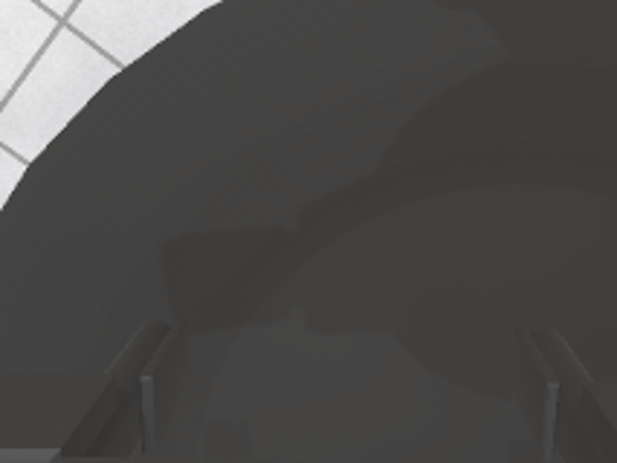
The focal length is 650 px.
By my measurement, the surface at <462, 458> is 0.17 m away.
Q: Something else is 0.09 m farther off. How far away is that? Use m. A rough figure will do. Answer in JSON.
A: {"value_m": 0.26}
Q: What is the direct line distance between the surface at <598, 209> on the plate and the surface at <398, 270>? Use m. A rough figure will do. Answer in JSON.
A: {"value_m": 0.05}
